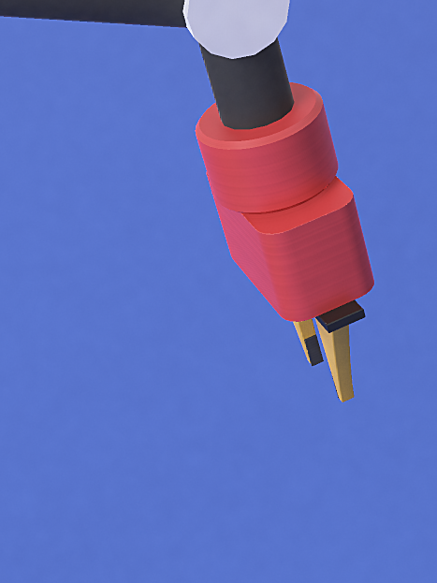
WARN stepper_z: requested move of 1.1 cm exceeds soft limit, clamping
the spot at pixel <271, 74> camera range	76.7 cm.
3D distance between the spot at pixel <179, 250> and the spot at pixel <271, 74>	96 cm.
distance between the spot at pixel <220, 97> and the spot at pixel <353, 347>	77.5 cm.
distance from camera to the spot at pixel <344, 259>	79.2 cm.
